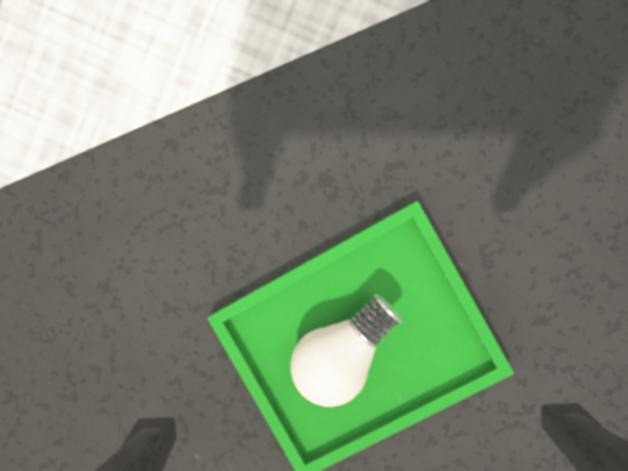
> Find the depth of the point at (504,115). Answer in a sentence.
The point at (504,115) sits about 25.8 cm away.
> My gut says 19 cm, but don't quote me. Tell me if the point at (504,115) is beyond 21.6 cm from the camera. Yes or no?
yes
